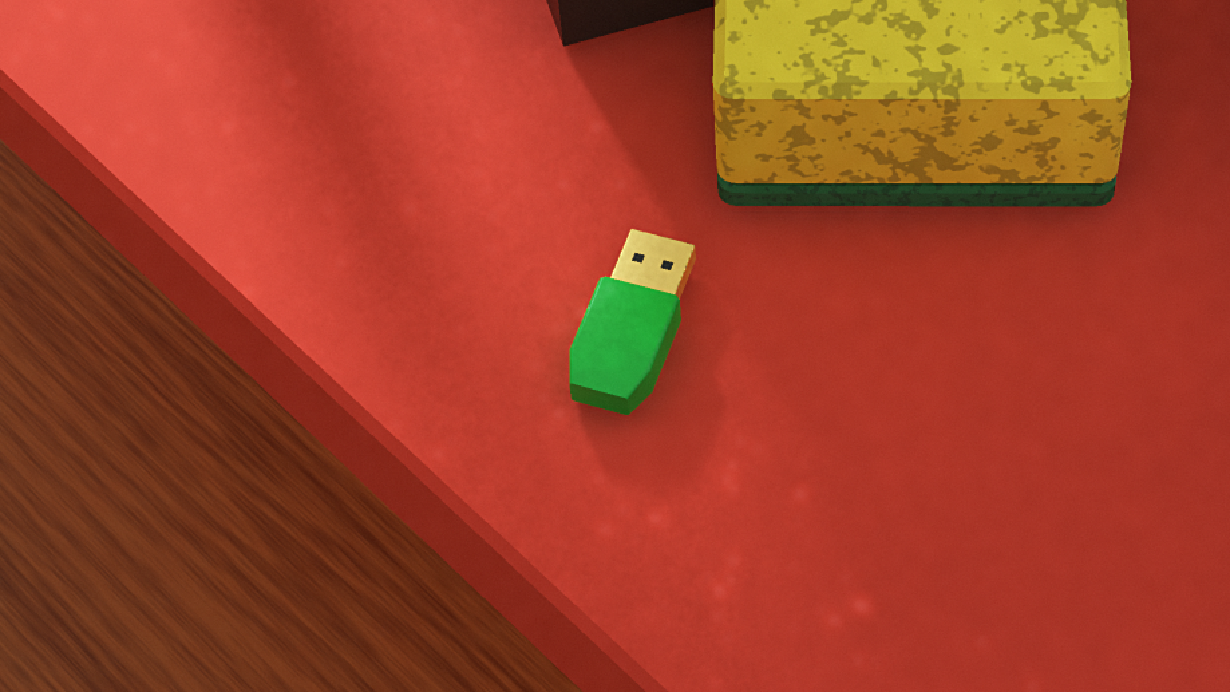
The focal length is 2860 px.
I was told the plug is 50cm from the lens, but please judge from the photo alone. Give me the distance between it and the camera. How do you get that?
Physical size: about 1.6 cm
Endpoints: (588, 304), (672, 338)
Size in the image = sqrt((672 - 588)^2 + (338 - 304)^2) = 91 px
Distance from the camera = focal length * physical size / size in the image = 2860 * 1.6 / 91 = 50.3 cm
